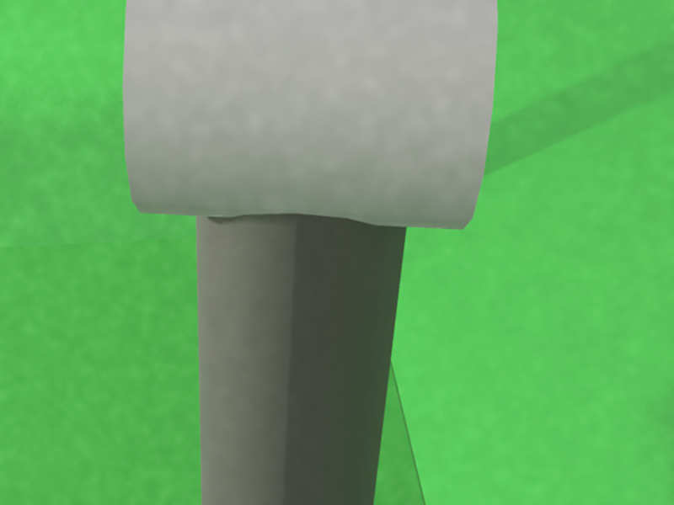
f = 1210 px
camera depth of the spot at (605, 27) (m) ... 2.677
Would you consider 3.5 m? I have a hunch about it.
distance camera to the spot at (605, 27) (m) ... 2.677
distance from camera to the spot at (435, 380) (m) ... 1.872
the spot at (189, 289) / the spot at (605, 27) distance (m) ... 1.869
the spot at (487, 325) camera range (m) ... 1.967
